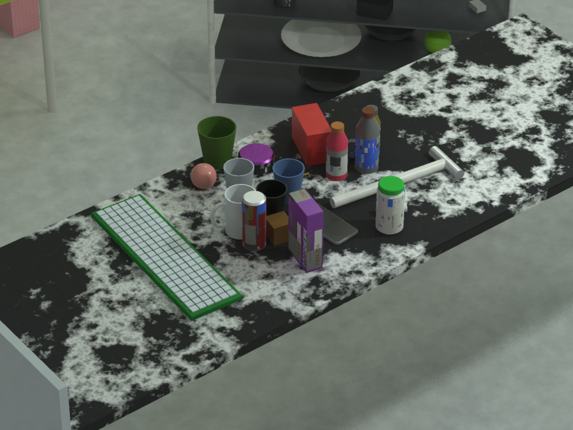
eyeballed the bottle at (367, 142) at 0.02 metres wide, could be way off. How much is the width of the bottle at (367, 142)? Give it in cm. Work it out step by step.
Distance from the camera ≈ 472.0 cm
Opposite edges: (356, 139), (379, 140)
Apparent size = √((379 - 356)² + (140 - 139)²) = 23 px
Focal length ≈ 2050 px
Actual size = distance from the camera × apparent size / focal length = 472.0 × 23 / 2050 = 5.3 cm
